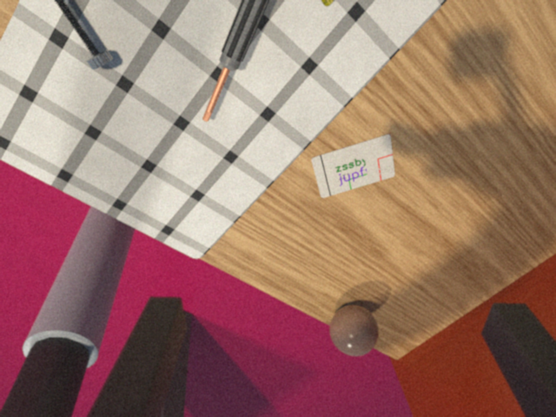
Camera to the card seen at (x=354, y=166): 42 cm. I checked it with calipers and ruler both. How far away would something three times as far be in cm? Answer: 126 cm
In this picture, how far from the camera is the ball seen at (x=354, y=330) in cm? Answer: 50.1 cm
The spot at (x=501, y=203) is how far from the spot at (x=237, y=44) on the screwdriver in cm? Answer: 37.3 cm
